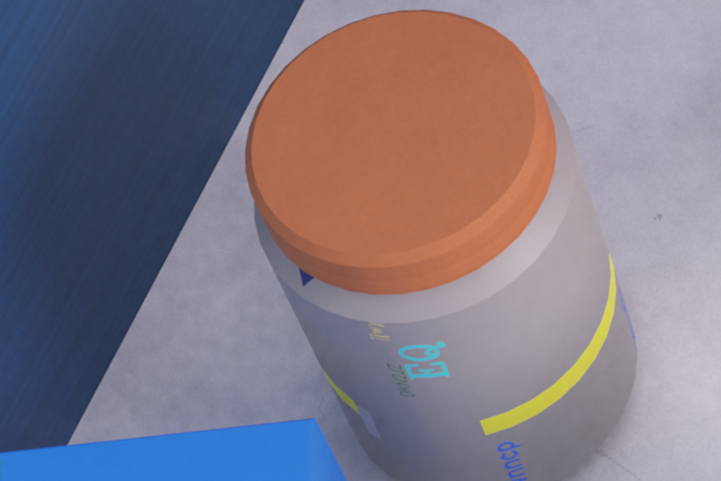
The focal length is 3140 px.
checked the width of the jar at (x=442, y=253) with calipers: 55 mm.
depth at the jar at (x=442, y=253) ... 509 mm
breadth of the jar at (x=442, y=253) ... 55 mm
